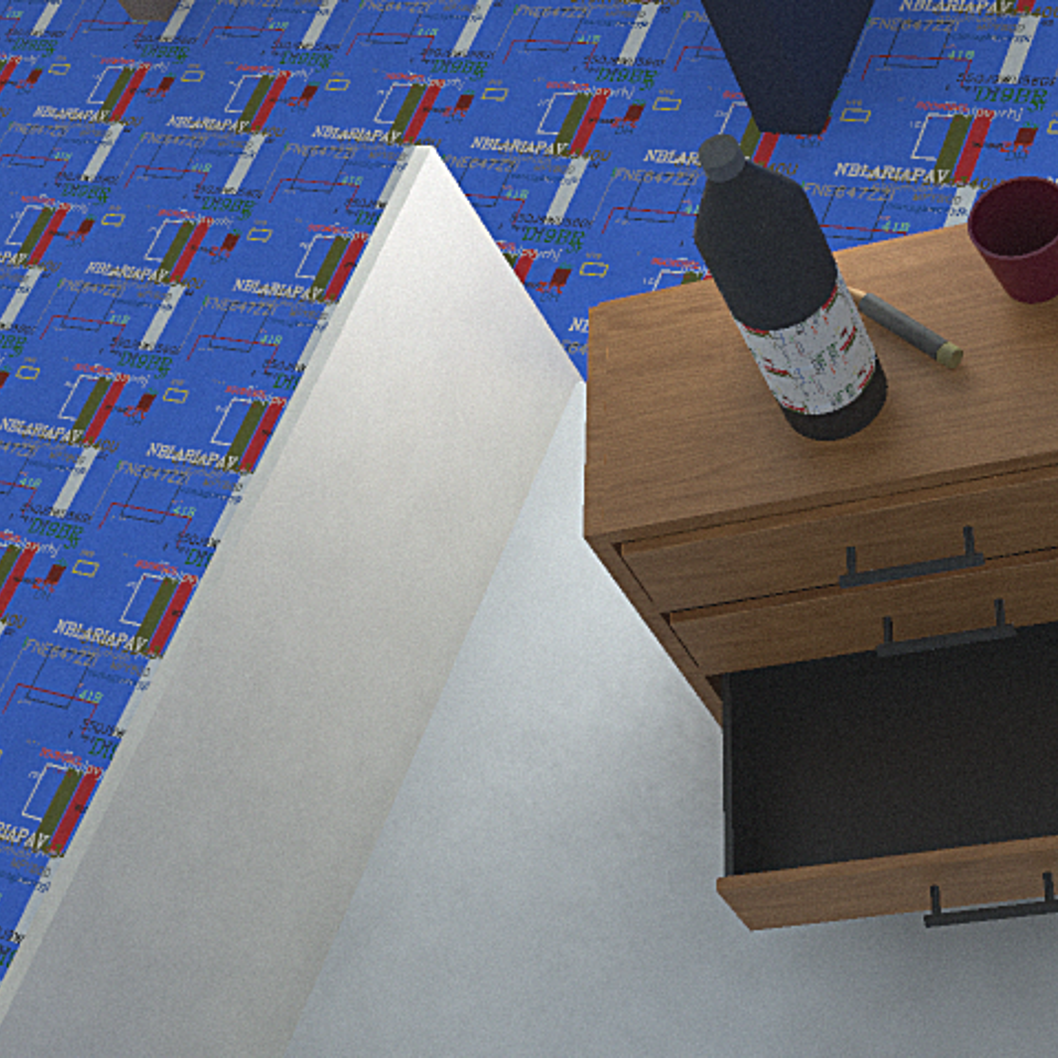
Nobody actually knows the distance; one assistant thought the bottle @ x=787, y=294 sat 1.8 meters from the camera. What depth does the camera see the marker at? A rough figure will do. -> around 1.7 meters
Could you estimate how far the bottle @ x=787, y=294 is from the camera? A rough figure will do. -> around 1.5 meters
